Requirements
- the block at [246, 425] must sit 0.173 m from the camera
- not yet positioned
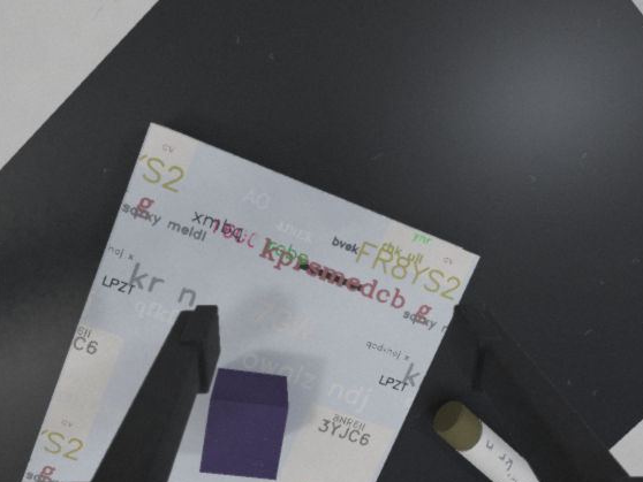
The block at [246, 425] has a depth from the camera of 0.175 m.
